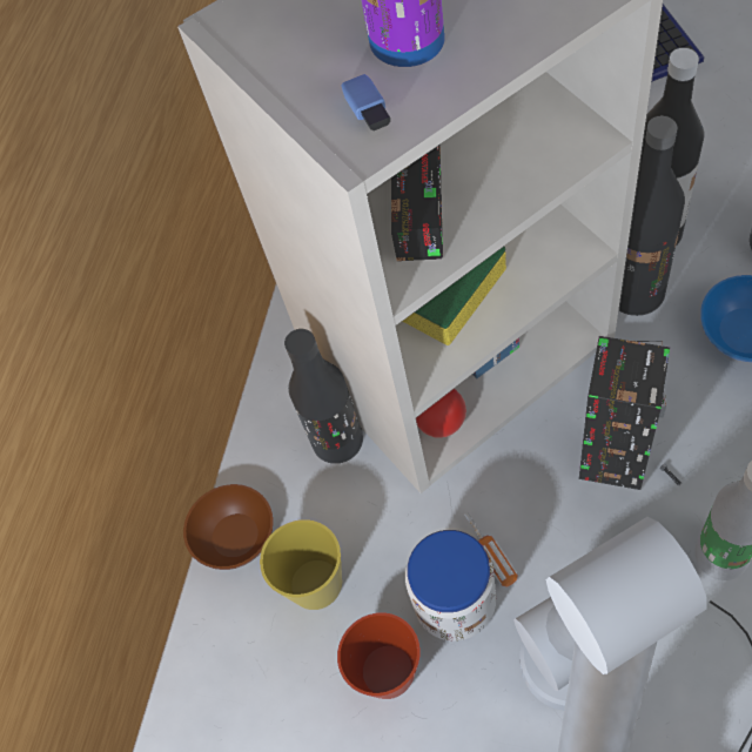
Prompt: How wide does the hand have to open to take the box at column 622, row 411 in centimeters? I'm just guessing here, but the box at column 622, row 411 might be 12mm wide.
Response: 7.1 centimeters

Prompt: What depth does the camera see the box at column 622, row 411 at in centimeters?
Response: 103.2 centimeters

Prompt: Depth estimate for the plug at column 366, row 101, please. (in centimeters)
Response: 73.7 centimeters

